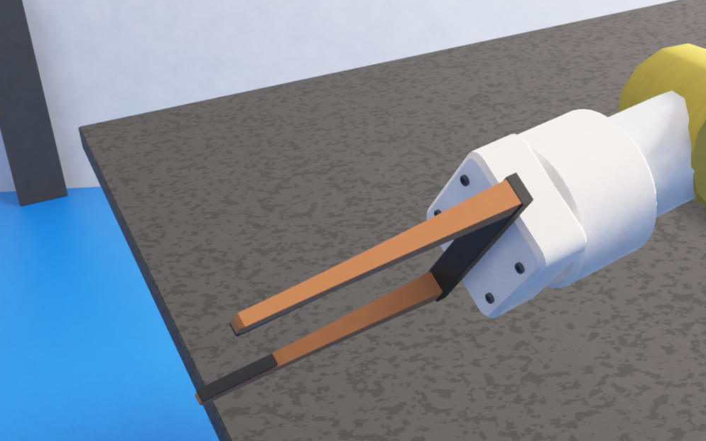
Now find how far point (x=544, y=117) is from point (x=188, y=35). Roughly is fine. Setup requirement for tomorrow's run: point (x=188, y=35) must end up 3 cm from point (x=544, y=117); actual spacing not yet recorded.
251 cm

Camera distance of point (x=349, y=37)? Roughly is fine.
352 cm

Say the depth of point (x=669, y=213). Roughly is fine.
98 cm

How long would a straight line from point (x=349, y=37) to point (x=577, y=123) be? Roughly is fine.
305 cm

